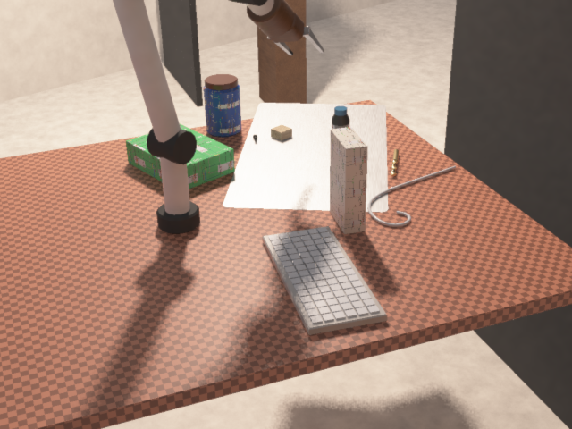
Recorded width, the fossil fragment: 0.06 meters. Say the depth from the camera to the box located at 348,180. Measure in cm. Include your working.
Physical size ≈ 20.0 cm
Edges: (349, 127), (349, 233)
Apparent size = 233 − 127 = 106 px
Focal length ≈ 810 px
Distance = focal length × physical size / apparent size = 810 × 20.0 / 106 = 152.8 cm
